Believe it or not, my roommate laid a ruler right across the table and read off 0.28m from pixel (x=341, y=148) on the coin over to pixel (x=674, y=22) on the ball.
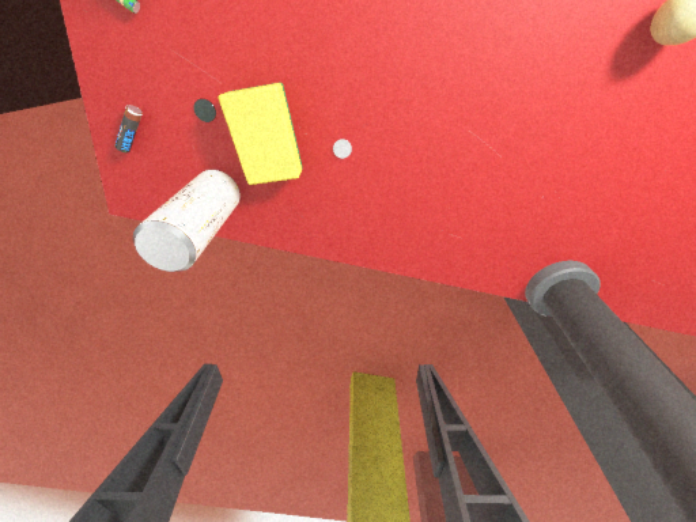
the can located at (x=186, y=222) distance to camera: 0.259m.
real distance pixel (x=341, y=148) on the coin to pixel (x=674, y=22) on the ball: 0.28m.
